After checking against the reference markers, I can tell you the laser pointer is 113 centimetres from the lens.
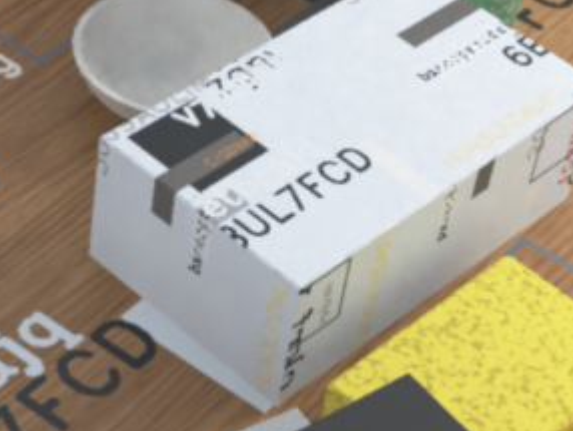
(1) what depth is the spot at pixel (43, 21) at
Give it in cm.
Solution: It's 88 cm away.
